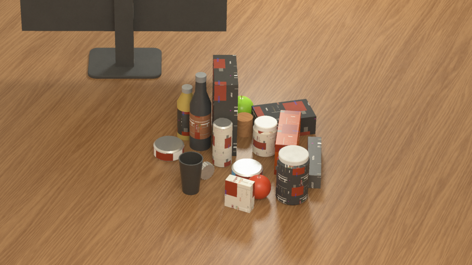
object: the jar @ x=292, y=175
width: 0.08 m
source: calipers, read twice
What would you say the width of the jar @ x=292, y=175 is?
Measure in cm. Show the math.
Physical span = 8.0 cm, as given
So the width is 8.0 cm.
